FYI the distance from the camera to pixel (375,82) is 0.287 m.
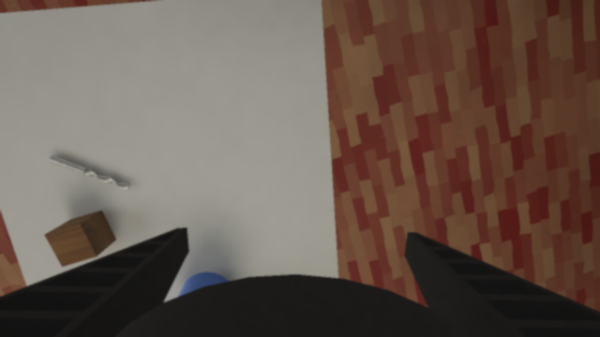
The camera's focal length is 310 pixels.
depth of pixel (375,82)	0.287 m
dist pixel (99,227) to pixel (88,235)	0.017 m
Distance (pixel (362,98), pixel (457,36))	0.101 m
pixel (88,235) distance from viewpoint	0.278 m
